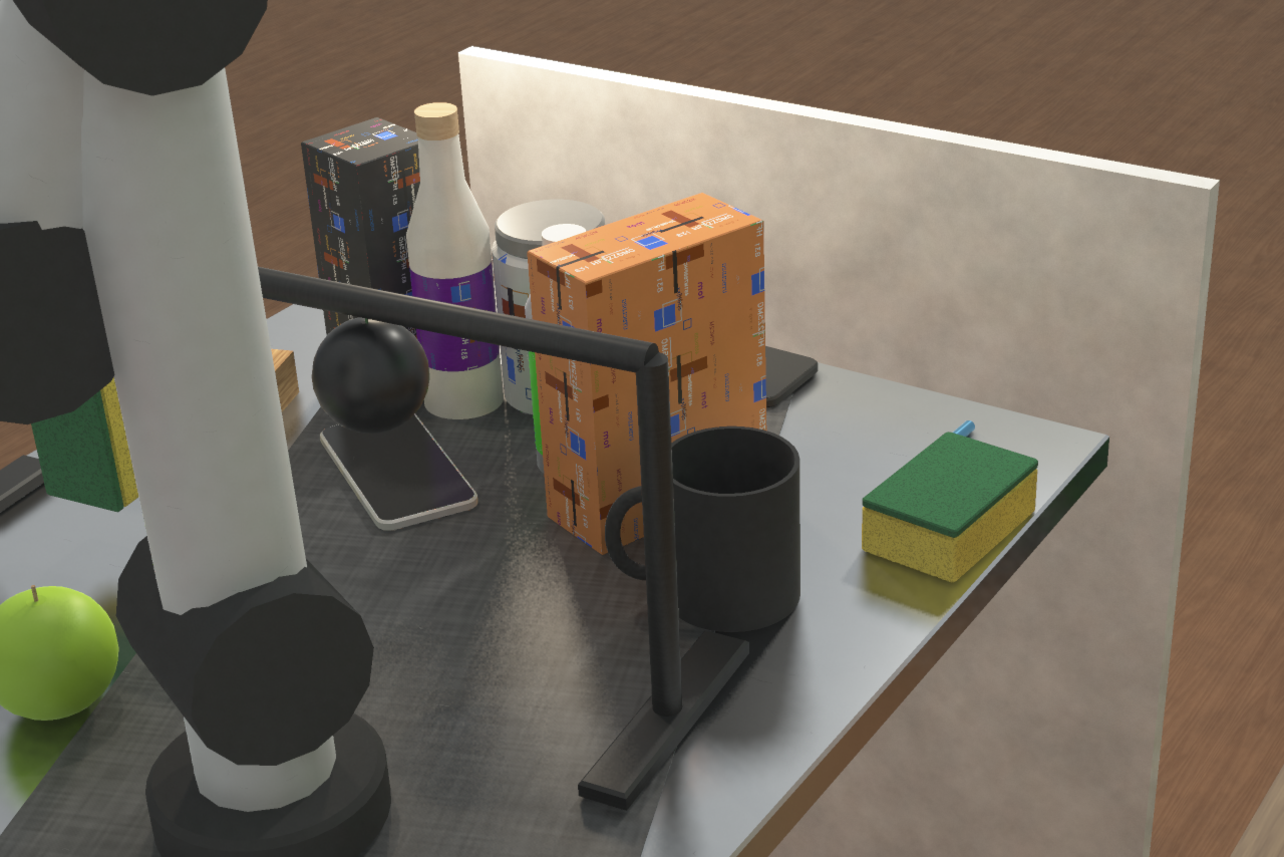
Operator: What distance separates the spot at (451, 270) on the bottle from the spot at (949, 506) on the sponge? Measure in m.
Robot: 0.4m
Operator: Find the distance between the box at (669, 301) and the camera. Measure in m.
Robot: 1.27m
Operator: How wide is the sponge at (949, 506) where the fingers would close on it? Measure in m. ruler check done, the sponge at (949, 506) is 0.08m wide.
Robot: 0.08m
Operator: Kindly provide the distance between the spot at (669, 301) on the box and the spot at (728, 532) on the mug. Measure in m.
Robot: 0.16m
